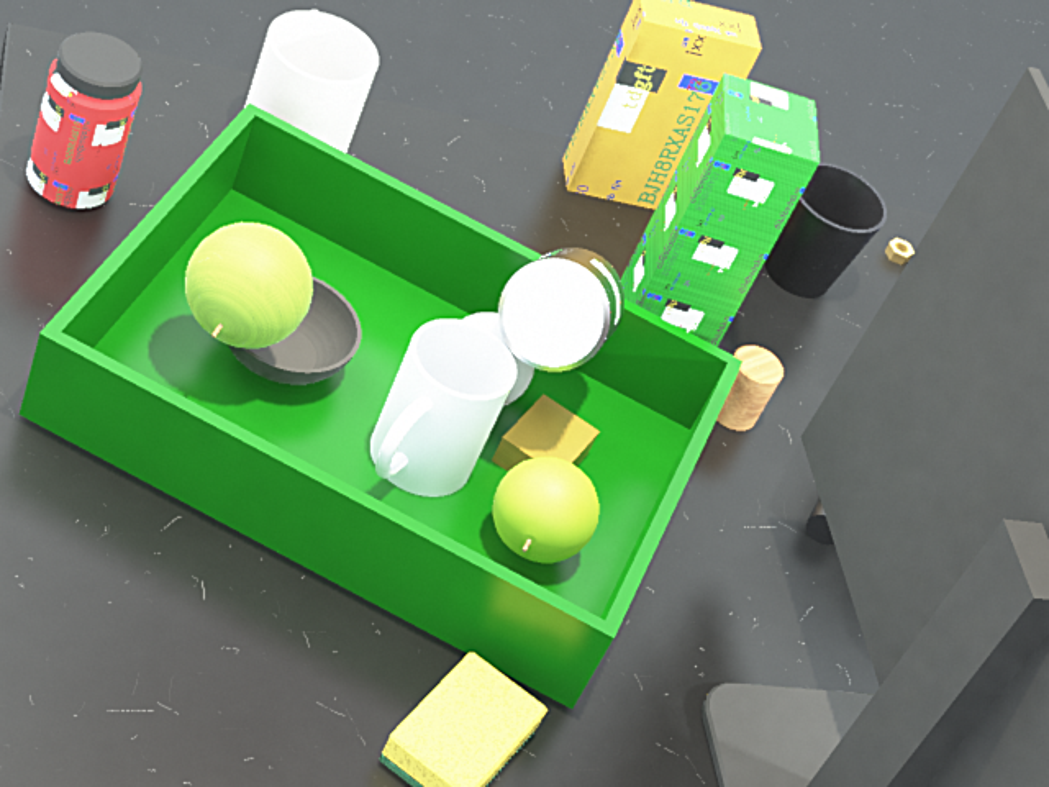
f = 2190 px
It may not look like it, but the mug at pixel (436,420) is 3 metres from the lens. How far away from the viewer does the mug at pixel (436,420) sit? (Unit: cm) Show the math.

Distance ≈ 300.0 cm (your figure)
Answer: 300.0 cm
